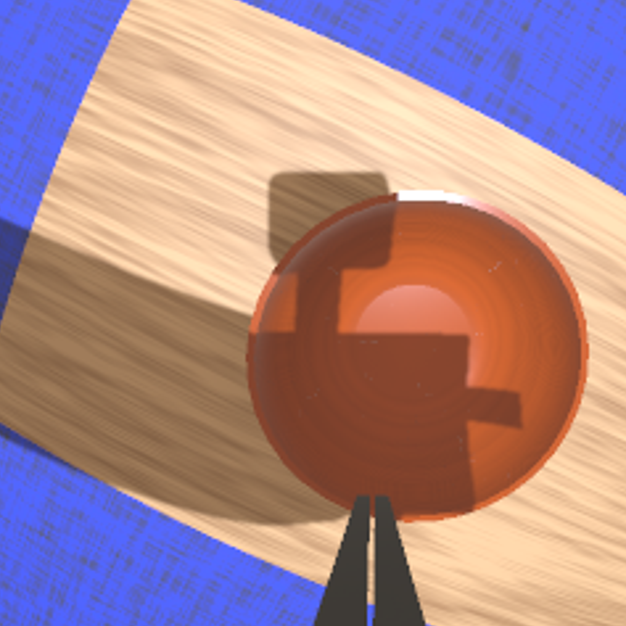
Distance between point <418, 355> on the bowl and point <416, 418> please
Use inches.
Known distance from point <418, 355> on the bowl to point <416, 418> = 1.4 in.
1.4

